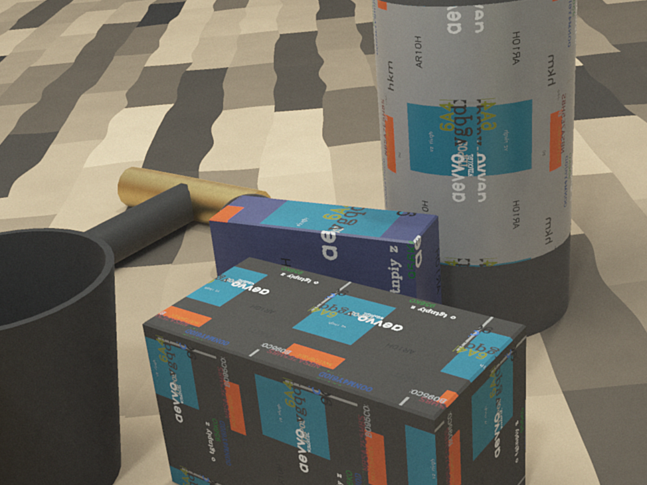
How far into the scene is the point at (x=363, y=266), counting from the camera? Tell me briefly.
It's 39.1 cm away.

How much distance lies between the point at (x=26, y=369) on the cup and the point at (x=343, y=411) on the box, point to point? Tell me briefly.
Approximately 10.9 cm.

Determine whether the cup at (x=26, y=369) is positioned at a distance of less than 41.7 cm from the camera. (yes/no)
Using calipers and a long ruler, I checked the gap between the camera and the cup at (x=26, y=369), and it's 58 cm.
no

